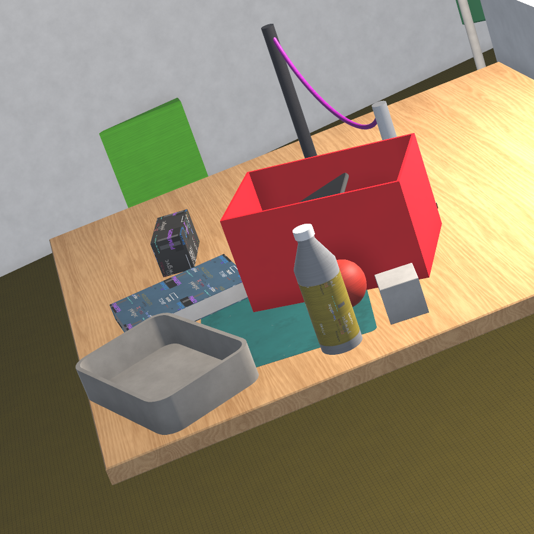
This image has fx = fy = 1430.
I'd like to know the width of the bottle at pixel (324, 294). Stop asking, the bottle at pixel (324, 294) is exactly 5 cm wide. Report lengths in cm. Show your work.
Actual span = 5.0 cm (your figure)
There's nothing to calculate: the width is 5.0 cm.
